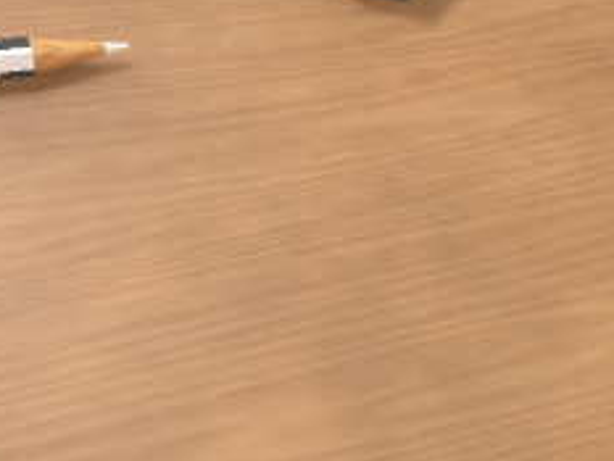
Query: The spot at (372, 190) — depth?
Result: approximately 27.1cm
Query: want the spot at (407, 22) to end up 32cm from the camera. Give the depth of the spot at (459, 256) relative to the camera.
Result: approximately 26.7cm
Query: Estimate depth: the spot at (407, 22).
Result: approximately 30.6cm
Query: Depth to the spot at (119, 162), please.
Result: approximately 25.6cm
